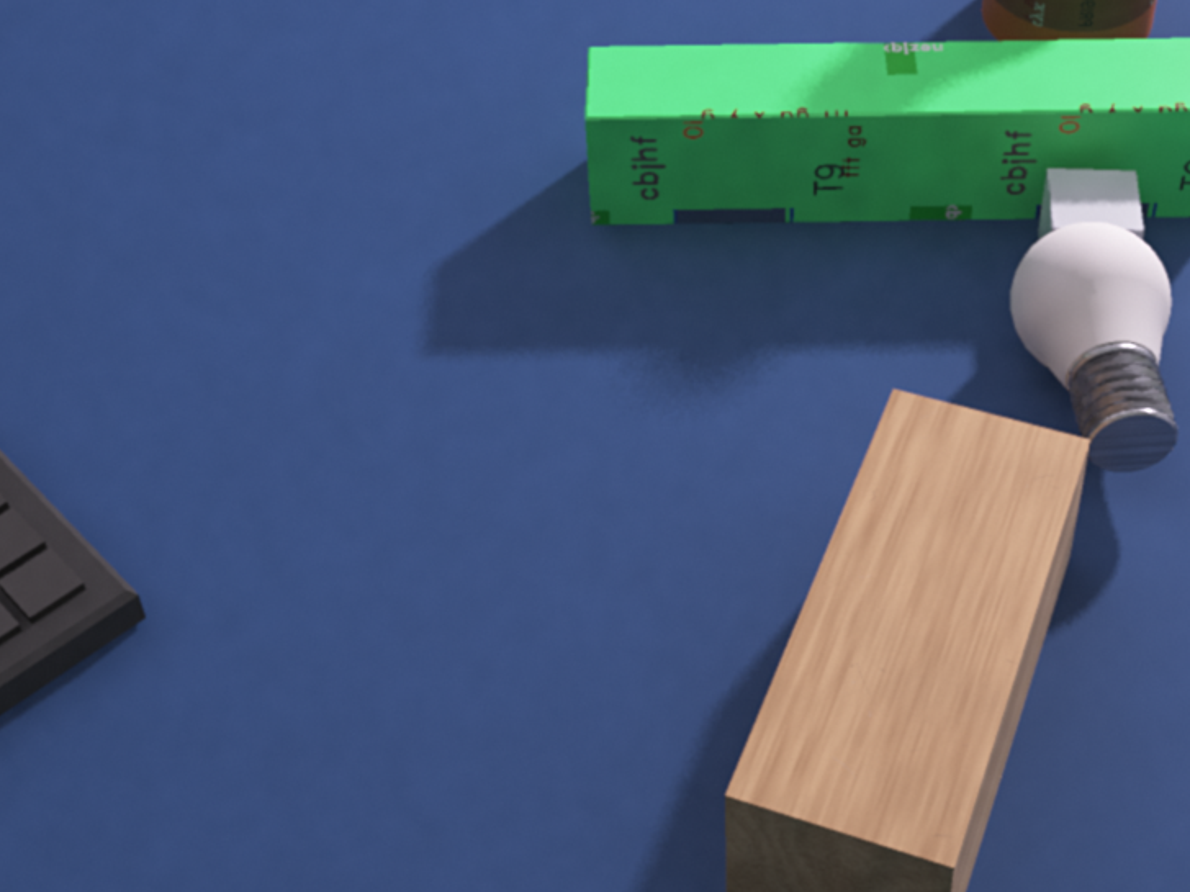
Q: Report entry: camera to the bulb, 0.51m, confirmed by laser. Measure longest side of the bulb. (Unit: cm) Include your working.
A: Distance from the camera = 51.0 cm (from the question)
Edge pixels: (1086, 222), (1100, 468)
Apparent size = sqrt((1100 - 1086)^2 + (468 - 222)^2) = 246 px
Focal length: about 2140 px
Real size = distance from the camera * apparent size / focal length = 51.0 * 246 / 2140 = 5.9 cm
